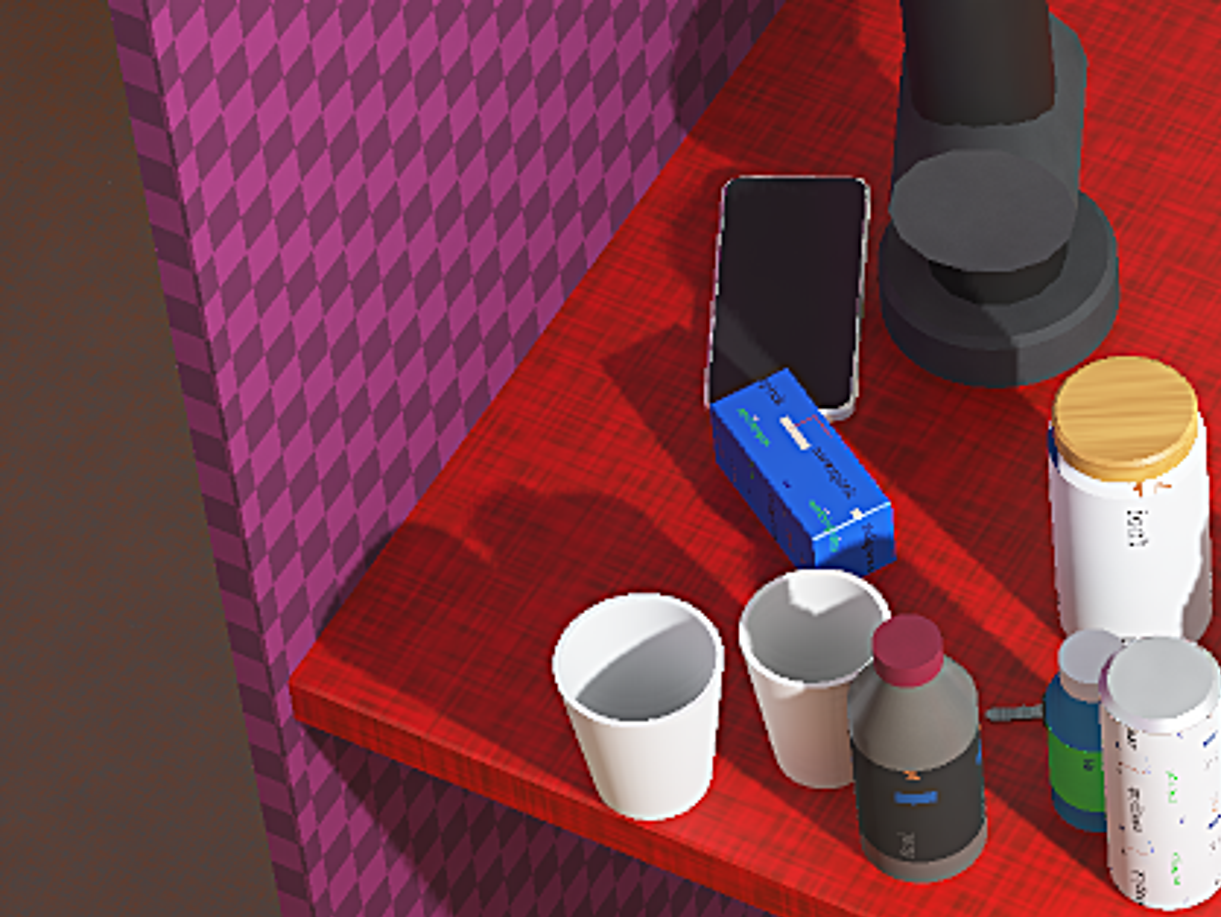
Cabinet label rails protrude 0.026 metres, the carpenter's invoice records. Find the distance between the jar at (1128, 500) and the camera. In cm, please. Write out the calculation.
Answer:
True size ≈ 6.8 cm
Edges: (1053, 504), (1207, 496)
Size in the image = √((1207 − 1053)² + (504 − 496)²) = 154 px
Focal length ≈ 8560 px
Depth = focal length × true size / size in the image = 8560 × 6.8 / 154 = 378.0 cm
